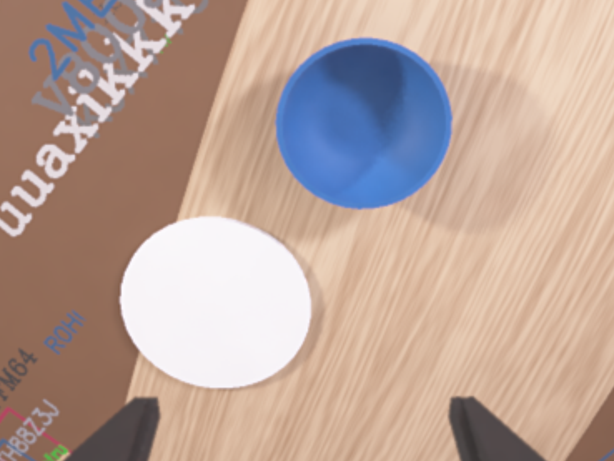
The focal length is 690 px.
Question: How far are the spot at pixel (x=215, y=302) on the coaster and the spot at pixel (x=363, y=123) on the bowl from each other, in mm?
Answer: Taking depth into account, the spot at pixel (x=215, y=302) on the coaster and the spot at pixel (x=363, y=123) on the bowl are 125 mm apart.

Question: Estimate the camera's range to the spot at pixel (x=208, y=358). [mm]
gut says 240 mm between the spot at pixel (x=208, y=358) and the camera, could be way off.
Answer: Measured from the camera, the spot at pixel (x=208, y=358) is 385 mm away.

